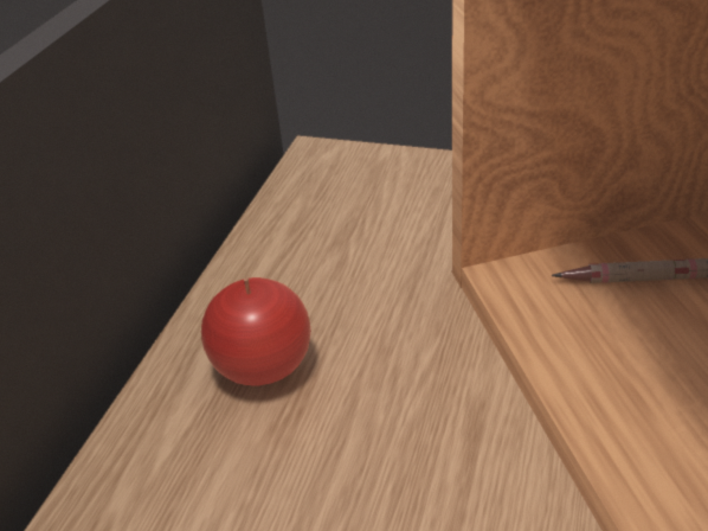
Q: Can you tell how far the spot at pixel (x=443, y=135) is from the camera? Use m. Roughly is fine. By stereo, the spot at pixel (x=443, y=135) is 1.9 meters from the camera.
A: 1.9 meters.
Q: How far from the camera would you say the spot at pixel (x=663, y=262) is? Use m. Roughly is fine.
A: 0.51 meters.
